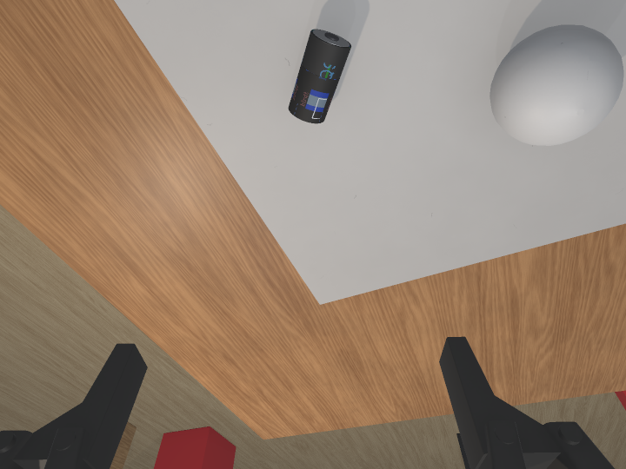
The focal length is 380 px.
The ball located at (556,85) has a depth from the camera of 0.2 m.
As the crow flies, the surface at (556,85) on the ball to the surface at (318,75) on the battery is 0.129 m.
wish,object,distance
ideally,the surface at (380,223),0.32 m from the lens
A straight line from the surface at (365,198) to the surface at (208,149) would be 0.133 m long.
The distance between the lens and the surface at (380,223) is 0.342 m.
